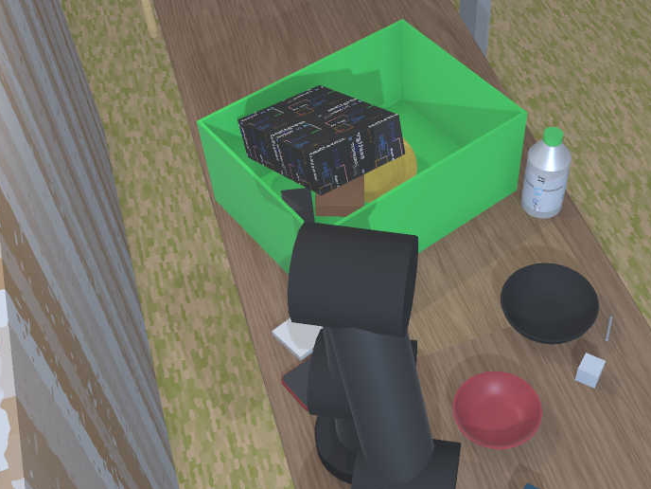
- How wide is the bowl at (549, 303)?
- Probably around 0.14 m.
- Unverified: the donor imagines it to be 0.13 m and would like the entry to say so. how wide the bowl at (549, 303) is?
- That'd be about 0.14 m.
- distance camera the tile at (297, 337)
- The camera is 1.32 m from the tile at (297, 337).
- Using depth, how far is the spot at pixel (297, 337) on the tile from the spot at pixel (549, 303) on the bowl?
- It's about 0.38 m.
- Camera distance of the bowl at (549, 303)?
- 1.38 m or so.
